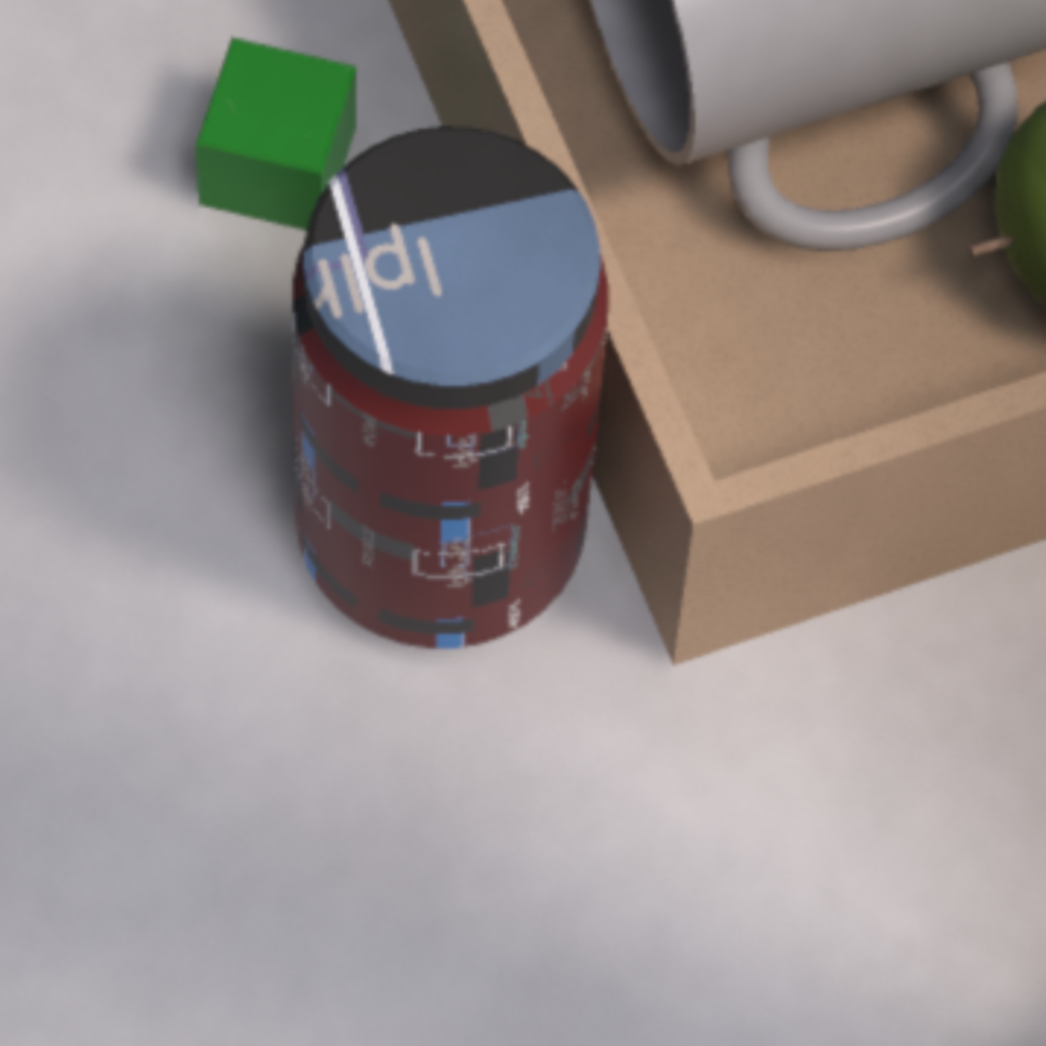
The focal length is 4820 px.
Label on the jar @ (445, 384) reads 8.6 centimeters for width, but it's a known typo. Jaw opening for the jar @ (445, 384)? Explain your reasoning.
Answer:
Distance ≈ 103.8 cm
Opposite edges: (293, 387), (600, 387)
Apparent size = 600 − 293 = 307 px
Real size = distance × apparent size / focal length = 103.8 × 307 / 4820 = 6.6 cm
